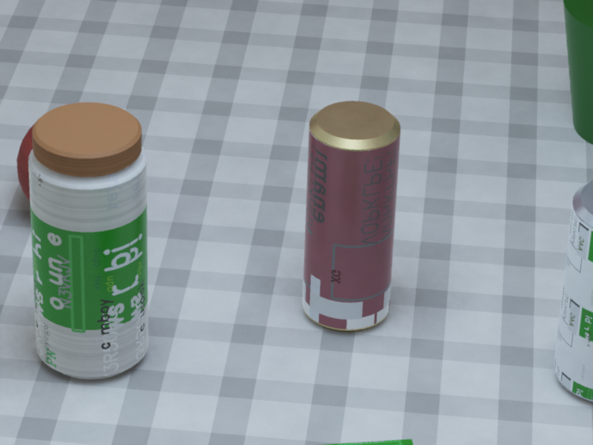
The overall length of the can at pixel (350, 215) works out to 0.14 m.
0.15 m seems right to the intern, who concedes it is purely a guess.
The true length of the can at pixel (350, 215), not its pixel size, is 0.14 m.
